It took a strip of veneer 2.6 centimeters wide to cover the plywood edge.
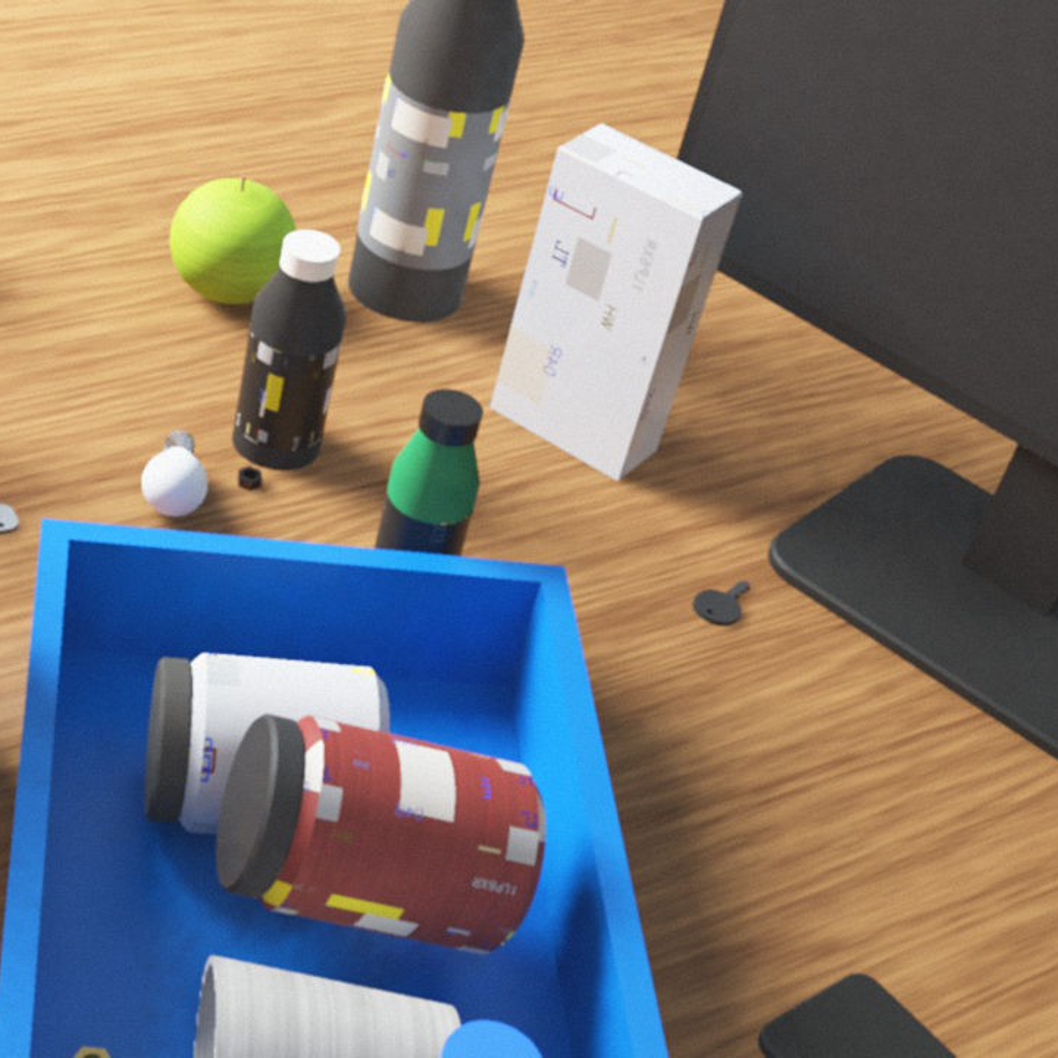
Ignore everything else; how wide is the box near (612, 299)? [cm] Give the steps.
Depth ≈ 116.0 cm
Opposite edges: (525, 274), (695, 331)
Size in pixels = sqrt((695 - 525)^2 + (331 - 274)^2) = 179 px
Focal length ≈ 2030 px
True size = depth * size in pixels / focal length = 116.0 * 179 / 2030 = 10.2 cm
